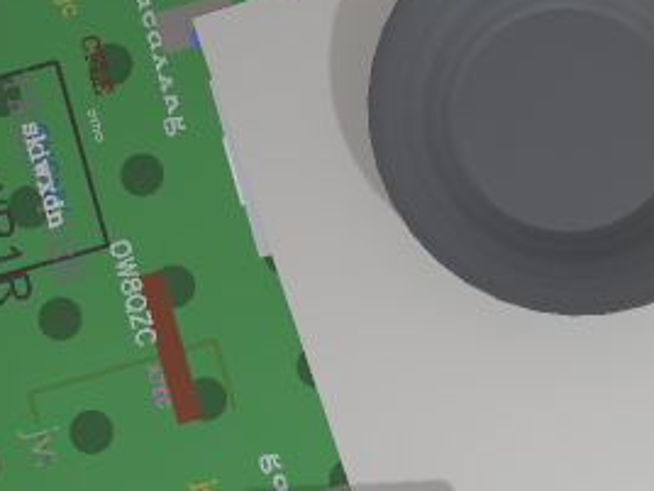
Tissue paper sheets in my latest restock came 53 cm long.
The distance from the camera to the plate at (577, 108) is 38 cm.
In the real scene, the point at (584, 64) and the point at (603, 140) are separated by 3 cm, point to point.
